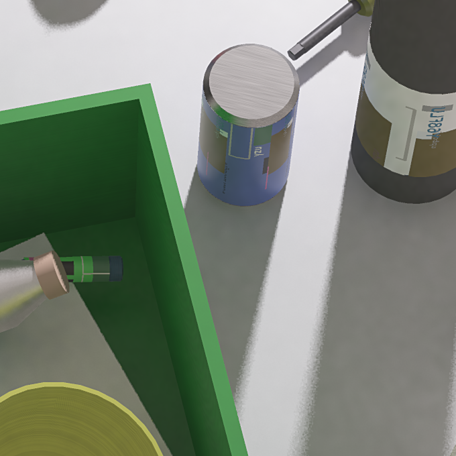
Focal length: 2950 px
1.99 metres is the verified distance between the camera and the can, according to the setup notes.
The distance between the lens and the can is 1.99 metres.
